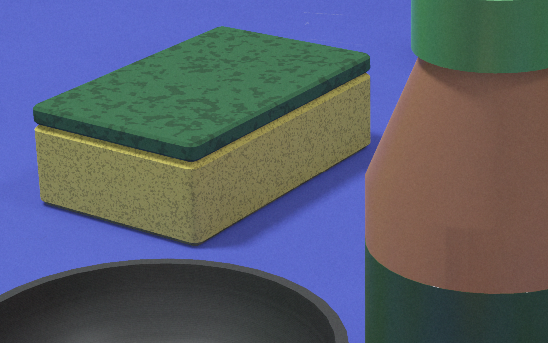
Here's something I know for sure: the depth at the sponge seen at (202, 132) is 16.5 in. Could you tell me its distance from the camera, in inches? 16.5 in
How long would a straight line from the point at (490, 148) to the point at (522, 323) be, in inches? 1.1 in
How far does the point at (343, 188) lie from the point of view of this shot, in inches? 18 in
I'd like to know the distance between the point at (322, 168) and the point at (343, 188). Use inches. 0.4 in
